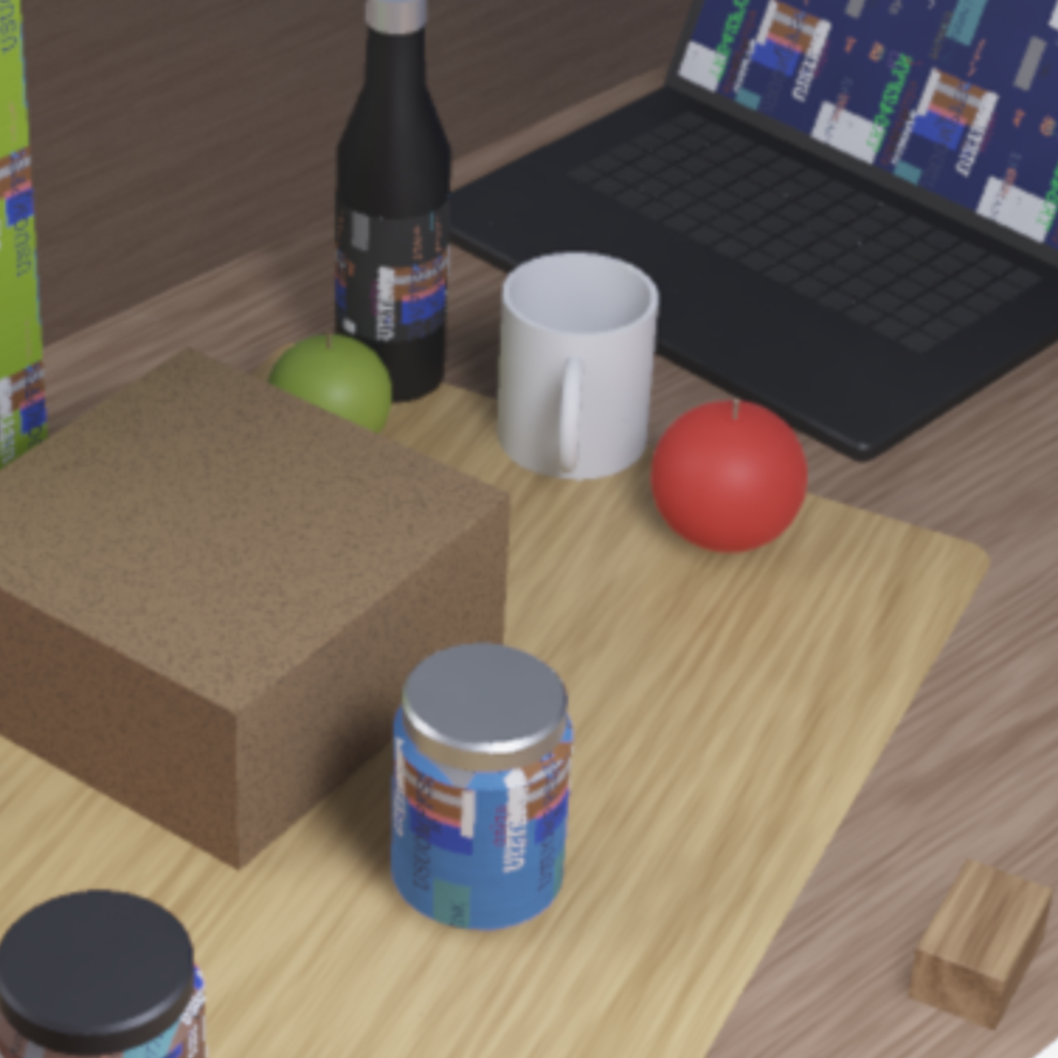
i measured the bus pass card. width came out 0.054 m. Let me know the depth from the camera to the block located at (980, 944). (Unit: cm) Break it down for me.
True size ≈ 4.5 cm
Opposite edges: (931, 918), (1029, 967)
Apparent size = √((1029 - 931)² + (967 - 918)²) = 110 px
Focal length ≈ 2950 px
Depth = focal length × true size / apparent size = 2950 × 4.5 / 110 = 120.7 cm
